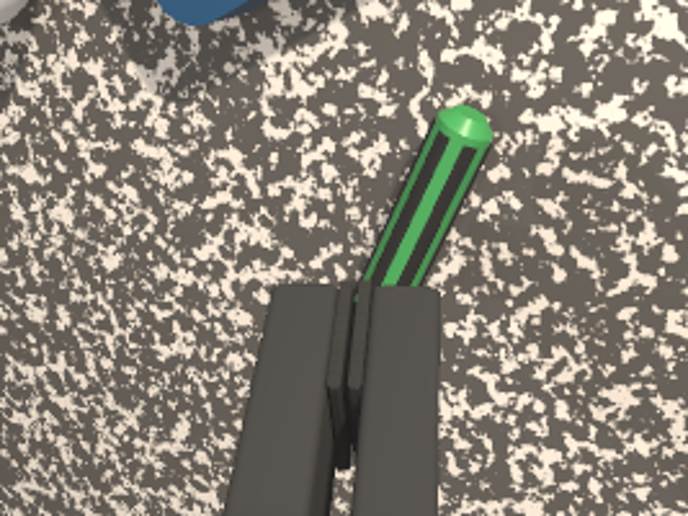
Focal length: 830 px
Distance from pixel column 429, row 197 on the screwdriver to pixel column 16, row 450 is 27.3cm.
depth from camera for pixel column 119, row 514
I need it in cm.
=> 41.1 cm
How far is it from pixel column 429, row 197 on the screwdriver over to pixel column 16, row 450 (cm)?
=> 27.3 cm
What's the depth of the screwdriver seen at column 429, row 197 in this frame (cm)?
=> 25.6 cm
